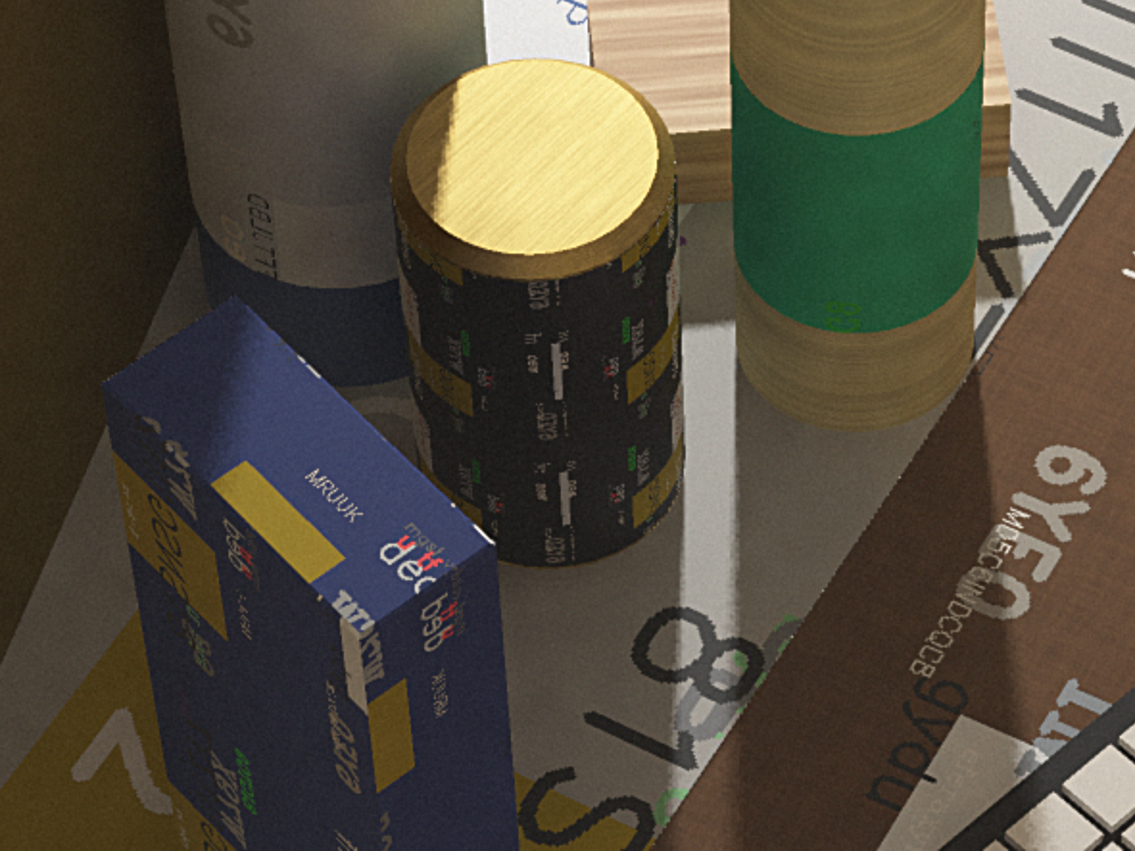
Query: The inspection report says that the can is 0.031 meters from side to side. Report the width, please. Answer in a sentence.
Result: The physical width of the can comes out to 0.031 meters.
